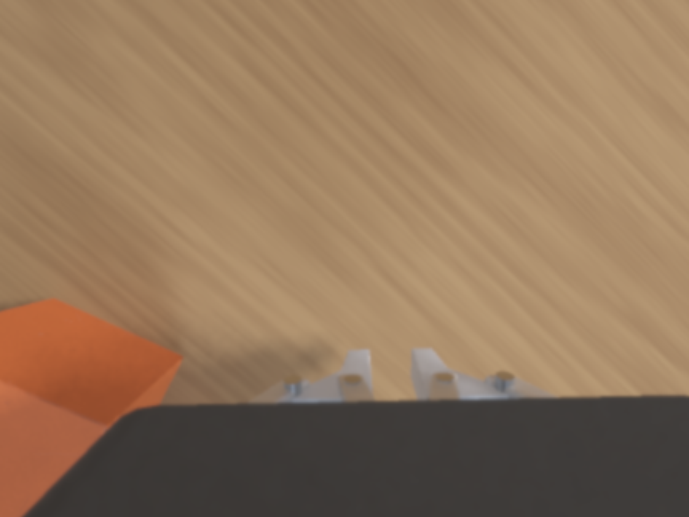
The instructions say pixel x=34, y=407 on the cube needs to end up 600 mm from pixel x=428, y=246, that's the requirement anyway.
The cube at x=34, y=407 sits 91 mm from the camera.
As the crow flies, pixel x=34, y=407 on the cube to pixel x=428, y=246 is 124 mm.
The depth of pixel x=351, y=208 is 141 mm.
